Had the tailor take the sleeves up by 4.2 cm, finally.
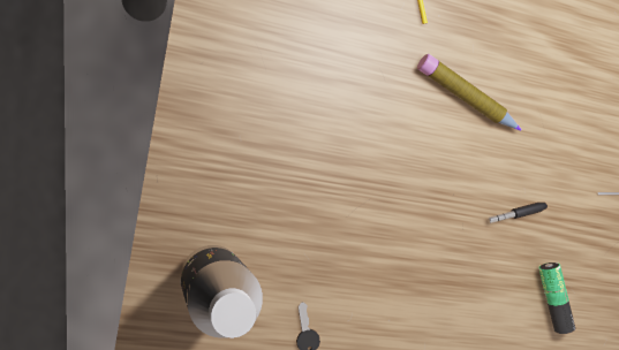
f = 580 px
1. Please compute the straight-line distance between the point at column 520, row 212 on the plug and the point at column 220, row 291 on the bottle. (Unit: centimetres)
about 33.1 cm
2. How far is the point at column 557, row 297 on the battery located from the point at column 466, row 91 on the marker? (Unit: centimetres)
about 23 cm
